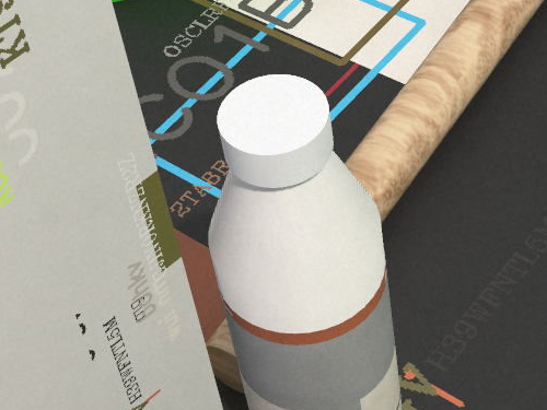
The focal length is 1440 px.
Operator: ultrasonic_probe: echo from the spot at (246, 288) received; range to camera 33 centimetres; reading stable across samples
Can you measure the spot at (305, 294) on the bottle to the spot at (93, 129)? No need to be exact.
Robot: It comes to 10 centimetres.
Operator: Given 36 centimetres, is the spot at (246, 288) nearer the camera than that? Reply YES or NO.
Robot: YES
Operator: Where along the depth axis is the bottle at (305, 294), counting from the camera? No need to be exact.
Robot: That's 33 centimetres.
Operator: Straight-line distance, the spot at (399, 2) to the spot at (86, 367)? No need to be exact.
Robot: 28 centimetres
